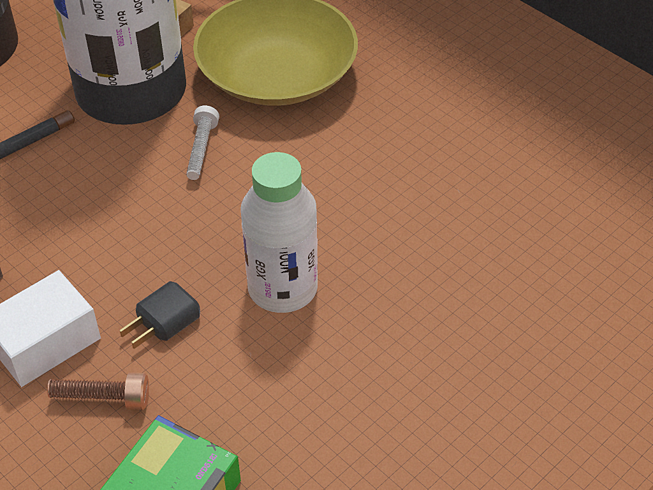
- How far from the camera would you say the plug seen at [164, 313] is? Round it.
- roughly 75 centimeters
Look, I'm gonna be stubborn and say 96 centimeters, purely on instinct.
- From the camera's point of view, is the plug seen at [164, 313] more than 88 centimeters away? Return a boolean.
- false
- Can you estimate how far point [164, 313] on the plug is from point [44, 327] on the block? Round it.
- roughly 8 centimeters
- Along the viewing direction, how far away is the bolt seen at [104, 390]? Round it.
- roughly 72 centimeters
